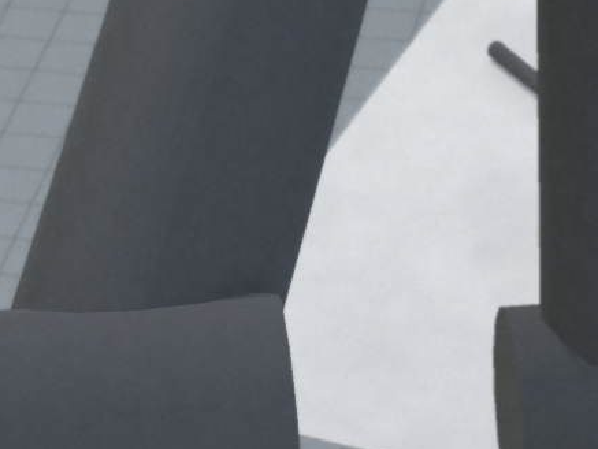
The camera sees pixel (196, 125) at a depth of 604 mm.
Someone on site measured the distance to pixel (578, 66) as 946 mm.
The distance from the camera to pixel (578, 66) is 946 mm.
